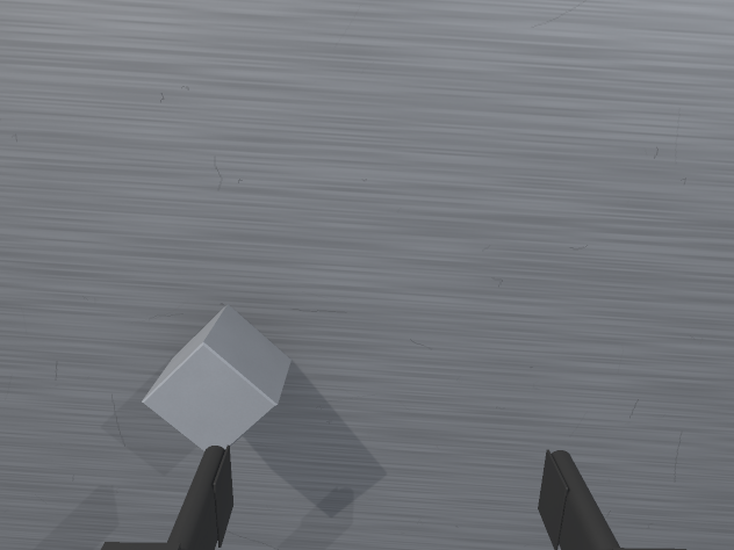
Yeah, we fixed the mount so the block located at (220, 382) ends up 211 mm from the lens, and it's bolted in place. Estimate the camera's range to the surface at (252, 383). Depth: 212 mm.
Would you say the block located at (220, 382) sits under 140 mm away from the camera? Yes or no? no
